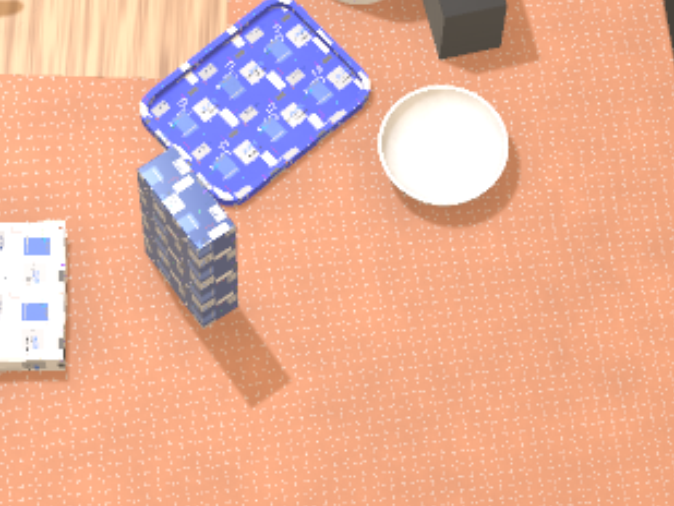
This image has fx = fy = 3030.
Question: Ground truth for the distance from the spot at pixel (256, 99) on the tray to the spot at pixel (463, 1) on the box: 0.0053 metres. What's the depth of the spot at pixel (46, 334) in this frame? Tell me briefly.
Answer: I'd estimate 2.57 metres.

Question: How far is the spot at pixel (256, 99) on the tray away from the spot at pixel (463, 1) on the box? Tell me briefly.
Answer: It looks closer to 0.21 metres, so I'd double-check that 0.0053 metres.

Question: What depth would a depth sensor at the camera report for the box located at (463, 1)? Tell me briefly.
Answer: Close to 2.63 metres.

